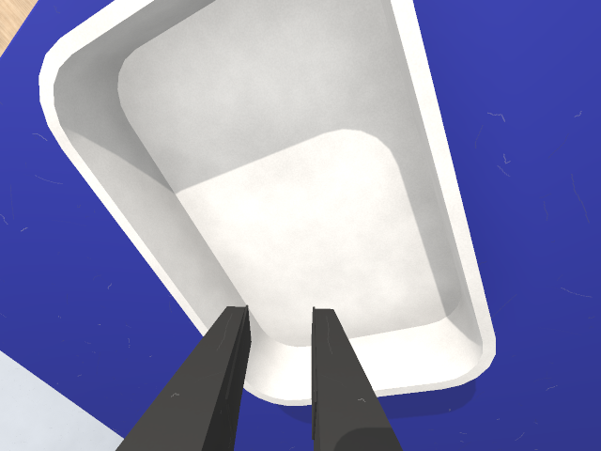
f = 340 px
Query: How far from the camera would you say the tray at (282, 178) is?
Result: About 7.6 inches.
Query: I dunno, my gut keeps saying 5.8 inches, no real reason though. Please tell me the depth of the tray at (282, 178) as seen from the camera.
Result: About 7.6 inches.
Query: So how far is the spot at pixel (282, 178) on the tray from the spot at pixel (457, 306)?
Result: About 5.5 inches.
